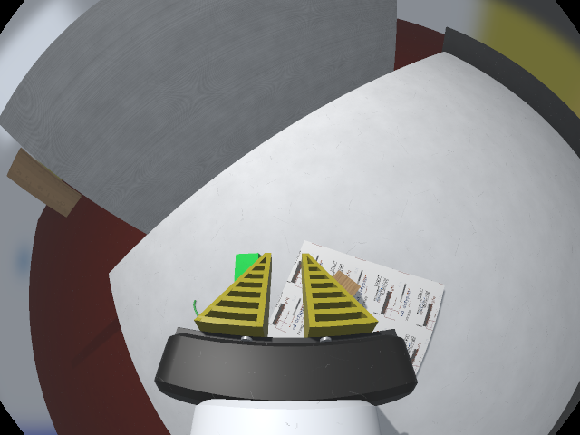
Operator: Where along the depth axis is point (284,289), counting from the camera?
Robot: Roughly 11.5 inches from the viewpoint.
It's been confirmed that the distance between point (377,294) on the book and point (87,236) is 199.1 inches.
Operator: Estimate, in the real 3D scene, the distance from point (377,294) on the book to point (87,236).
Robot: From what you told me, 199.1 inches.
